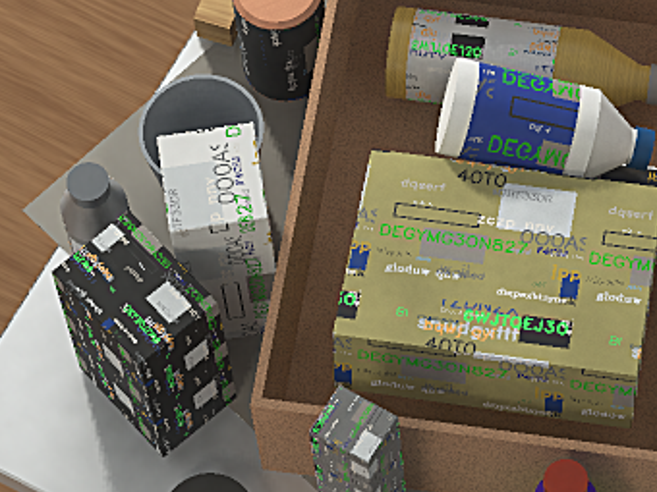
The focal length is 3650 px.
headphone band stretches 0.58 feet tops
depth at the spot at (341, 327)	8.1 feet.
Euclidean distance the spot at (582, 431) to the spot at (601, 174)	0.6 feet.
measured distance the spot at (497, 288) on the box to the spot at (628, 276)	0.3 feet.
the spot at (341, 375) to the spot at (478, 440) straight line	0.4 feet.
